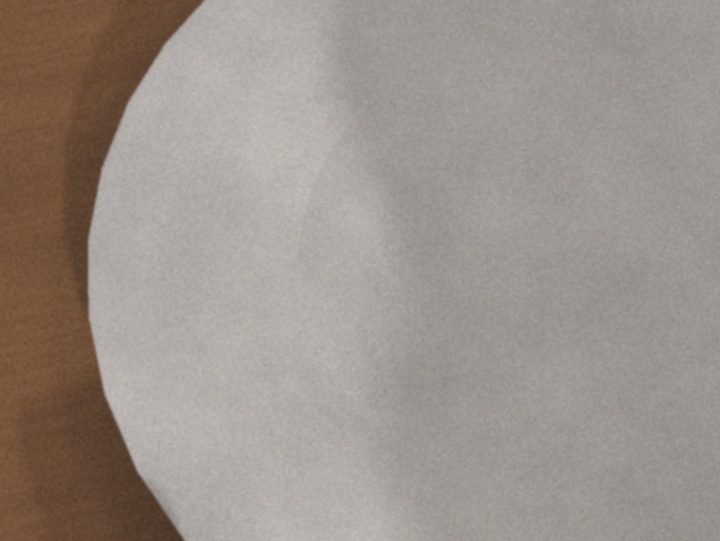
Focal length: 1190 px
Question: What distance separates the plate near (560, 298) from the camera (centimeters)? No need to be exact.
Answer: Estimated at 29 centimetres.

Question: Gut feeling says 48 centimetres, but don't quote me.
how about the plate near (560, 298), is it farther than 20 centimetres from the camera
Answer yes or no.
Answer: Yes

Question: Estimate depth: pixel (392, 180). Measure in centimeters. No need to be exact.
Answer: I'd estimate 30 centimetres.

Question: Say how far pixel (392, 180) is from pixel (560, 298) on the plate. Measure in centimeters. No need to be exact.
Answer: Just about 5 centimetres.

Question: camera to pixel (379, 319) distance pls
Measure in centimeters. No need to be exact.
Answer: Roughly 29 centimetres.

